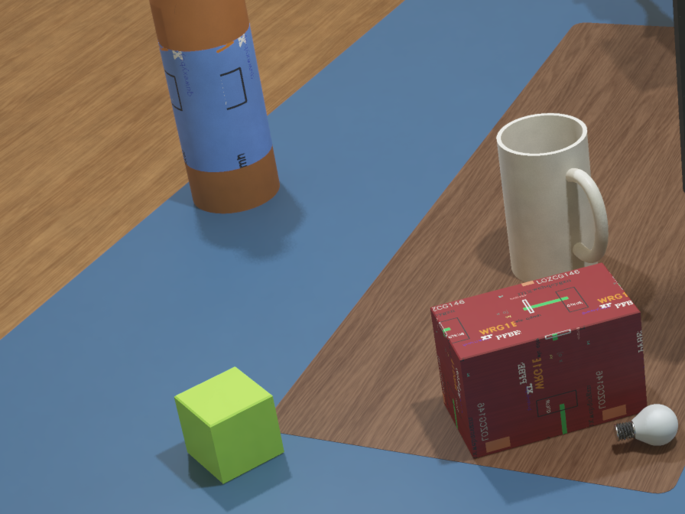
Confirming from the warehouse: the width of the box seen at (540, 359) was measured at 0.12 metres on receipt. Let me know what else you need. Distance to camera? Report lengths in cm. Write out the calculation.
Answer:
Physical size ≈ 12.0 cm (from the question)
Edges: (441, 385), (641, 333)
Size in pixels = sqrt((641 - 441)^2 + (385 - 333)^2) = 207 px
Focal length ≈ 1790 px
Depth = focal length * physical size / size in pixels = 1790 * 12.0 / 207 = 103.8 cm
